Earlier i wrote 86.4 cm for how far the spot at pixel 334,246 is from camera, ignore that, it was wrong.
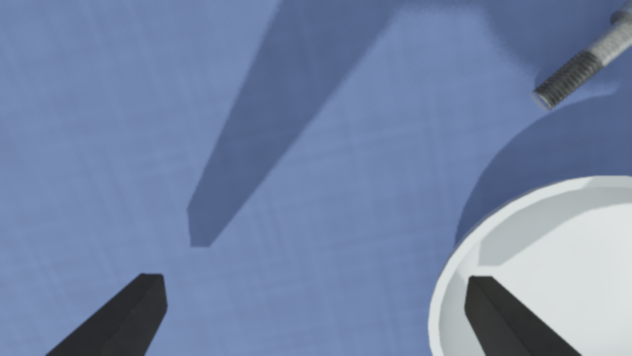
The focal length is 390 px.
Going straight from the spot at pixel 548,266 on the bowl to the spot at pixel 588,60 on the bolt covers 6.8 cm.
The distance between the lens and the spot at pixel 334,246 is 13.7 cm.
